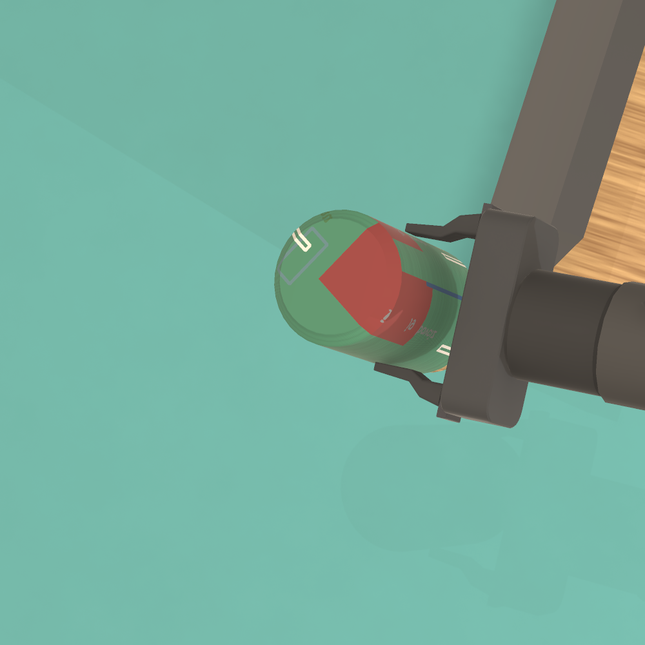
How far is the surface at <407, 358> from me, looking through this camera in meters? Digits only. 1.42
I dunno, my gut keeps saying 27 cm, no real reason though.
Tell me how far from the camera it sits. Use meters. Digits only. 1.42
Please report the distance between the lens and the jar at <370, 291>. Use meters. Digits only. 1.35
